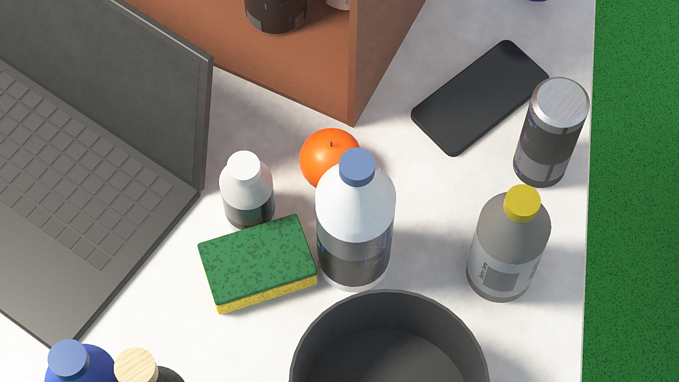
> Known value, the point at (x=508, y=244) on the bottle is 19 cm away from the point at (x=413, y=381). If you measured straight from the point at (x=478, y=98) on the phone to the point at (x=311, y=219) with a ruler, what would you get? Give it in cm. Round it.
25
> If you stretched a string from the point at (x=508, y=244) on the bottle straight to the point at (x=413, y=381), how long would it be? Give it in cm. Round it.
19
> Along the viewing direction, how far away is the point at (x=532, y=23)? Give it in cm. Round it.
144
